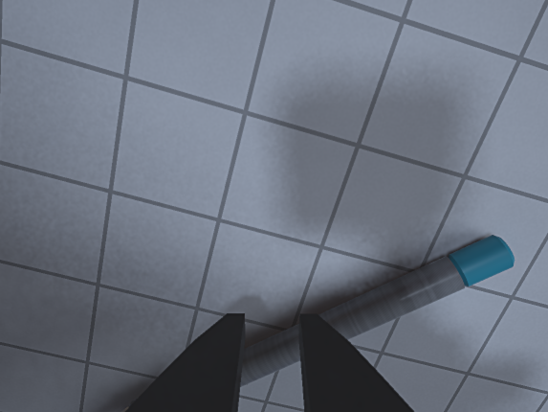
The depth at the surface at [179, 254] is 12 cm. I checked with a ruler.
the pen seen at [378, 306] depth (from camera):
11 cm.
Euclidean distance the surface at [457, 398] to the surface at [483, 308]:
4 cm.
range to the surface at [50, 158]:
11 cm.
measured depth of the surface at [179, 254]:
12 cm.
